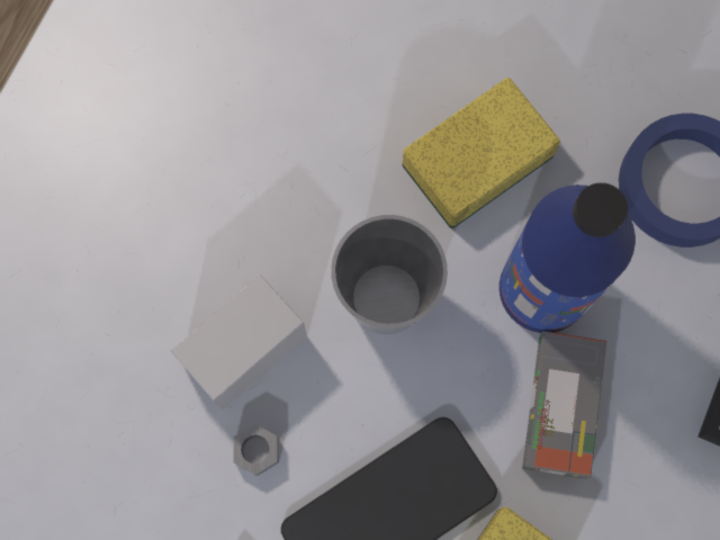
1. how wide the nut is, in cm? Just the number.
3.3
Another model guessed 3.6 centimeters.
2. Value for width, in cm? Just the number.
3.3
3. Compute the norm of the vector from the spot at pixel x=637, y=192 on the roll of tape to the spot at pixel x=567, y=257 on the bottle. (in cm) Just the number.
19.6
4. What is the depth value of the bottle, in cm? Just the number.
72.5
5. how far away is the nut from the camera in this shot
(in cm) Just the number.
85.8
